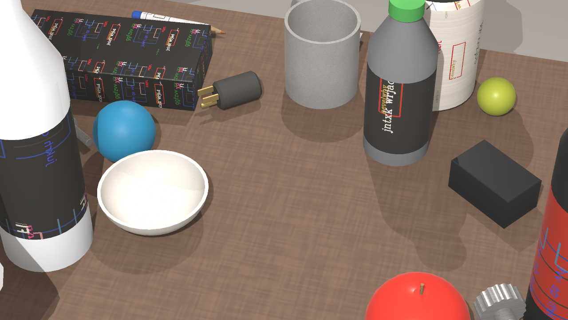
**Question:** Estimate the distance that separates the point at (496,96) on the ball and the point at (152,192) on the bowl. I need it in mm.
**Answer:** 327 mm or so.

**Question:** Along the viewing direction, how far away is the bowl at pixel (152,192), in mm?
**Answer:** That's 1041 mm.

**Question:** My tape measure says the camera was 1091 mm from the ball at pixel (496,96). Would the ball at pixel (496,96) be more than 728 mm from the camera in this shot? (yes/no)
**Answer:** yes

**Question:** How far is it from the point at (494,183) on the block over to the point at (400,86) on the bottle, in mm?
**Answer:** Straight line: 115 mm.

